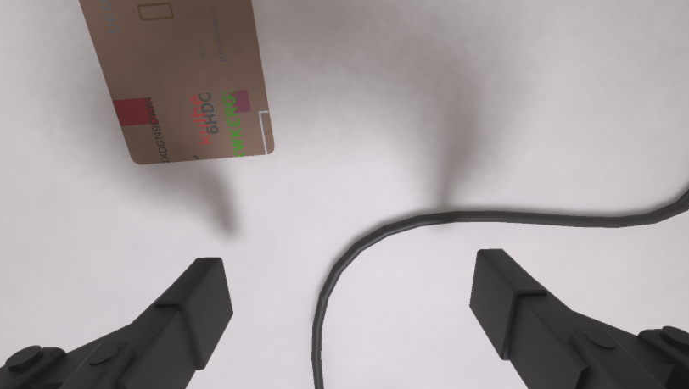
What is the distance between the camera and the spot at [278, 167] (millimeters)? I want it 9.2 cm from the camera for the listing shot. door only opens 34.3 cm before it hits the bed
108
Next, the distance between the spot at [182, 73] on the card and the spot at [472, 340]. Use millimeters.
174
